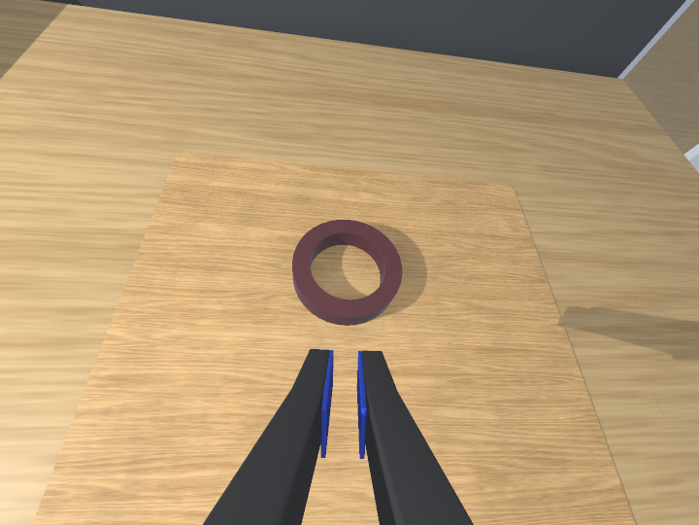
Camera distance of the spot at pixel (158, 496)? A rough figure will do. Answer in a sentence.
The depth is 22 centimetres.
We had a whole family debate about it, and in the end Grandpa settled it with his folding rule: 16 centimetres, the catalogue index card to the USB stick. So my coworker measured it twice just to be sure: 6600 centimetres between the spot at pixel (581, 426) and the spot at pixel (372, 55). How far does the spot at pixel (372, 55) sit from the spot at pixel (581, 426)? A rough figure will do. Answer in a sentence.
I think there's been a mix-up: it looks like 62 centimetres, not 6600 centimetres.
